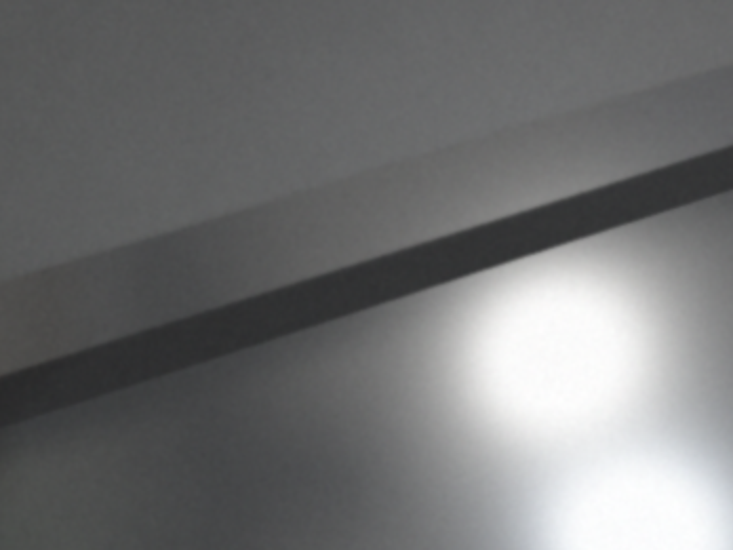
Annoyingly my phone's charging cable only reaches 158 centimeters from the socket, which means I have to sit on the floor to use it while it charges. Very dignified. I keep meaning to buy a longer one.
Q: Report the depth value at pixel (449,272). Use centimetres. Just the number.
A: 11
